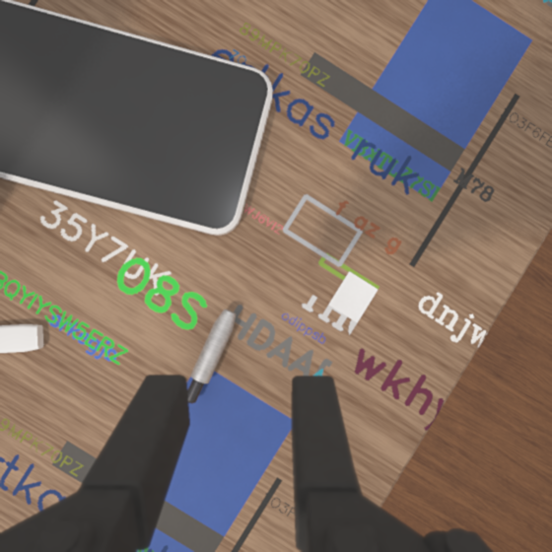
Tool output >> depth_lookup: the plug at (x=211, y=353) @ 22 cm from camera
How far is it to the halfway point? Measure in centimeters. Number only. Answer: 11
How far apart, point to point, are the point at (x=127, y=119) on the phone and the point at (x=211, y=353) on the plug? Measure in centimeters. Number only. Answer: 14.2
